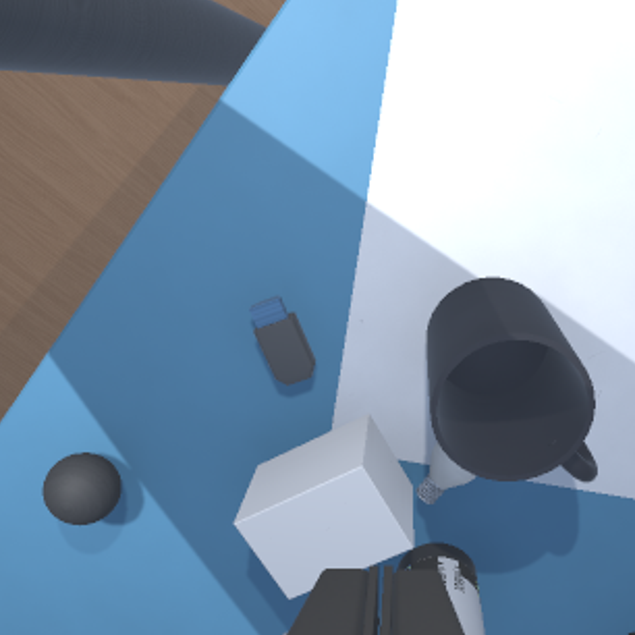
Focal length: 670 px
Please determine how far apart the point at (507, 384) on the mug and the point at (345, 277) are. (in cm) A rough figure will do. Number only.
11
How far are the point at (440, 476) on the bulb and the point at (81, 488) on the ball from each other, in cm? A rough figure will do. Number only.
21
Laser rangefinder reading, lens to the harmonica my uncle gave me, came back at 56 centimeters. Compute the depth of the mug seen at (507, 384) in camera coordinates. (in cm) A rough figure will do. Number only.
38
